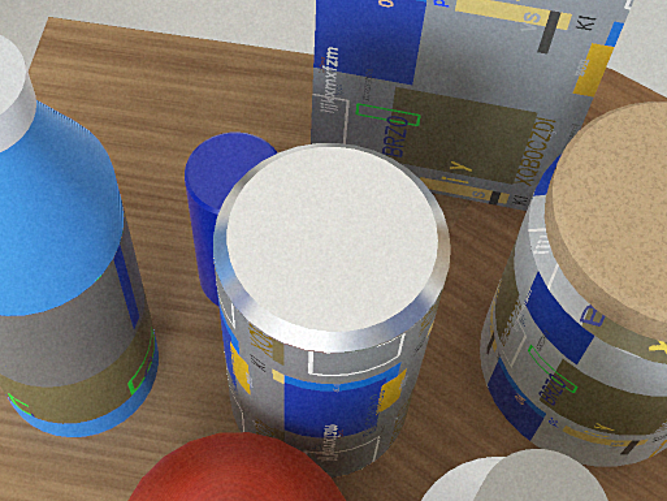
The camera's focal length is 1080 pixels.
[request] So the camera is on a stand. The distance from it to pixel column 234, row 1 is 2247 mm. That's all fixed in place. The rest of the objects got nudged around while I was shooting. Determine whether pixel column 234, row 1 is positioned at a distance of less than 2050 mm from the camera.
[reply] no
